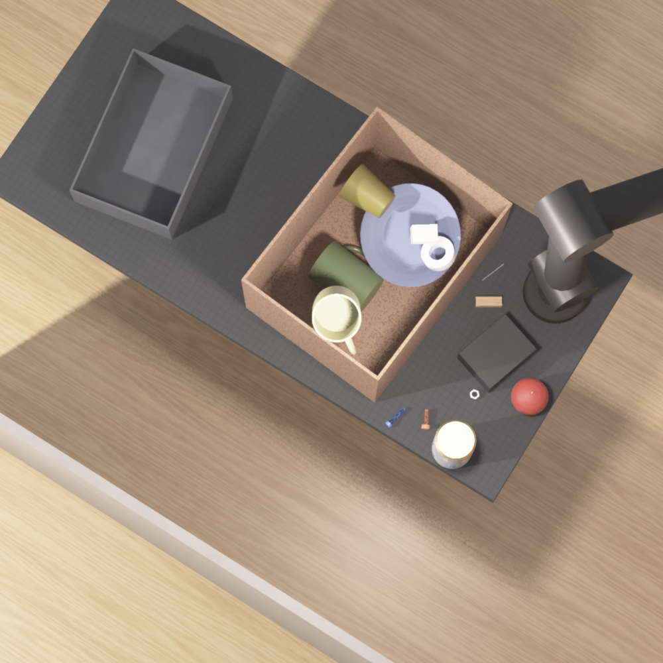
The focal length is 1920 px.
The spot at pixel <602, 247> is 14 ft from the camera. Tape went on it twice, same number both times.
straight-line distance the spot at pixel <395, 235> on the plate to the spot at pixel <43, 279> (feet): 3.4
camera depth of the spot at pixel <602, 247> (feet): 14
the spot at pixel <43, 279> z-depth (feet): 13.9
